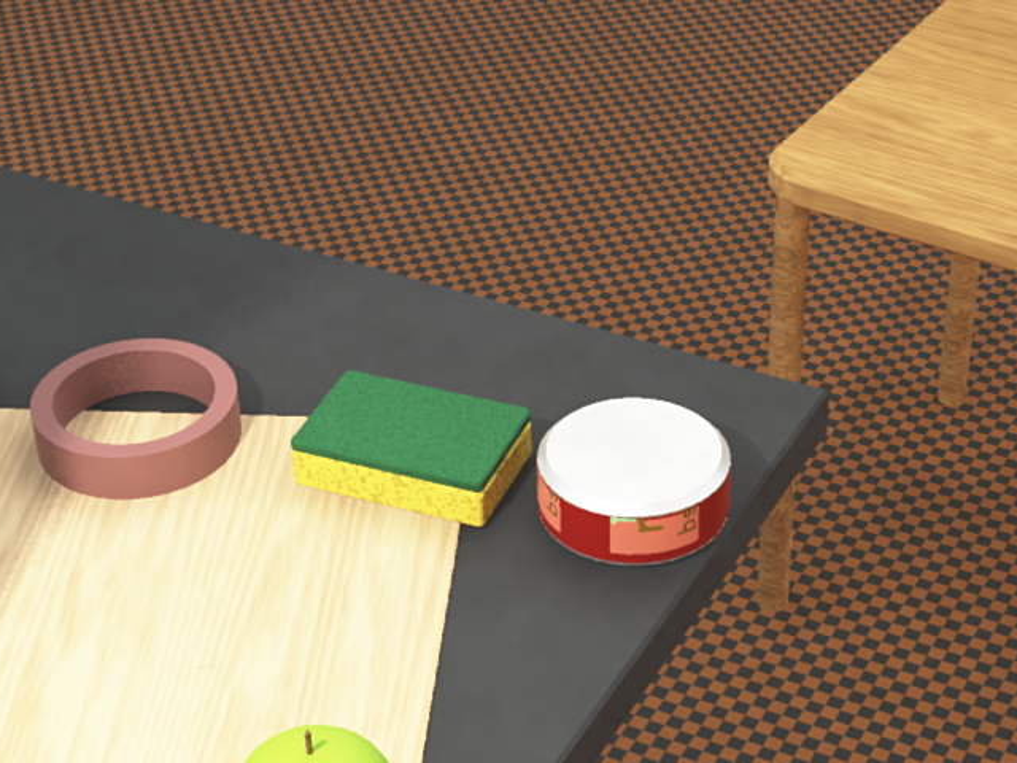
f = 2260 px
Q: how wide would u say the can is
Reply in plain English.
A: Close to 0.083 m.
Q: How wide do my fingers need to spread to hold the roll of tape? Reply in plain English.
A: Something like 0.094 m.
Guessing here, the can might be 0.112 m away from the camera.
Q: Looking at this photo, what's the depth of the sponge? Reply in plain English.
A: 1.013 m from the camera.
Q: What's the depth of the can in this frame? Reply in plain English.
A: Estimated at 0.975 m.
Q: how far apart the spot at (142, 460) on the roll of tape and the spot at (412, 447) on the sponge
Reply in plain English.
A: Roughly 0.122 m in a straight line.
